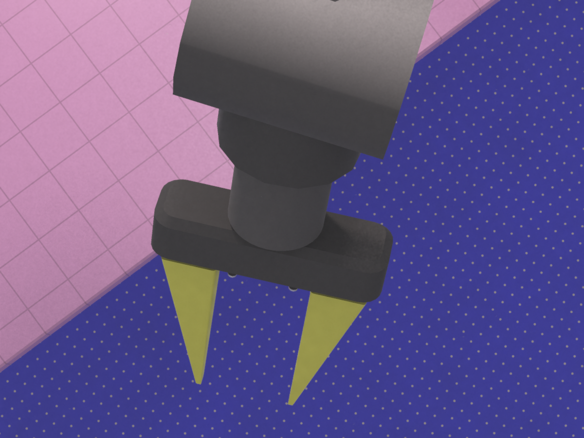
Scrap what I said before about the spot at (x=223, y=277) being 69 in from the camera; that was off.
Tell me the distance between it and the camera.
81.7 in
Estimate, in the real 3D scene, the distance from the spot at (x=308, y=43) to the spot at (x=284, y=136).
2.5 in
